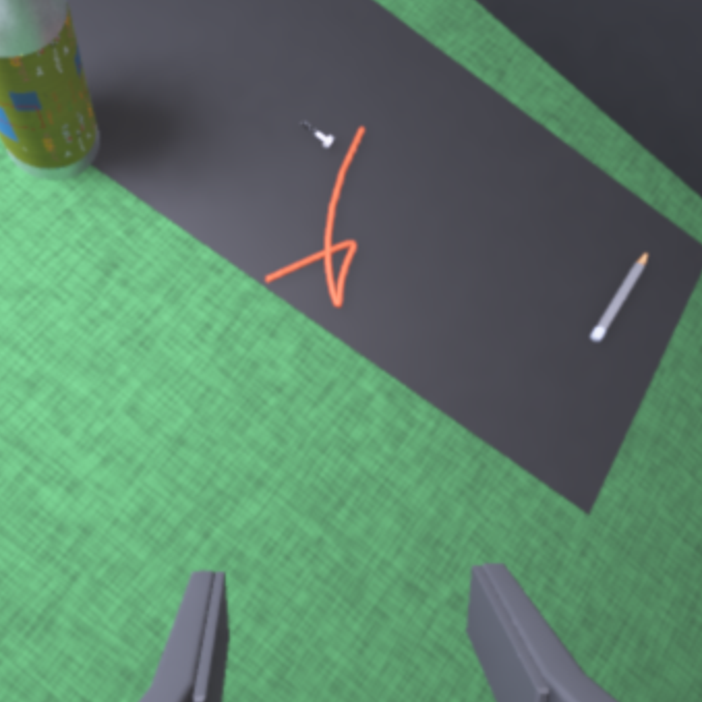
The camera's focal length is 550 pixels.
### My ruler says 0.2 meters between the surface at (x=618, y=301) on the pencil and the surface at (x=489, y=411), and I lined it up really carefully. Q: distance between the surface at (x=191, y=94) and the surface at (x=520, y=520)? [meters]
I get 0.547 meters.

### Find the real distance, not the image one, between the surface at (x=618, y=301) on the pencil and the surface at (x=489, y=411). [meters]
0.2 meters, as you mentioned.

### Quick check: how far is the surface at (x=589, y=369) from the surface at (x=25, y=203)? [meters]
Straight line: 0.597 meters.

